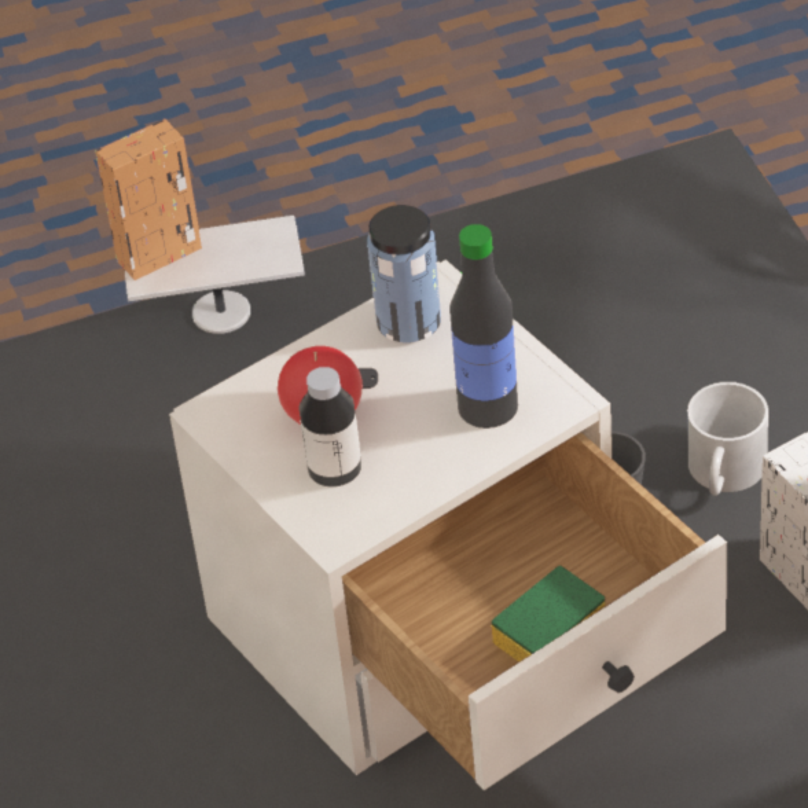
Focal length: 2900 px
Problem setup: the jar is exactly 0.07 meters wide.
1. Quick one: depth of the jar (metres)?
3.07 meters
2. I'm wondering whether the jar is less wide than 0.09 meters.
yes
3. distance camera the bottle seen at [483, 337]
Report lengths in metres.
2.97 meters
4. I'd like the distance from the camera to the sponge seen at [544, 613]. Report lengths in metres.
3.04 meters
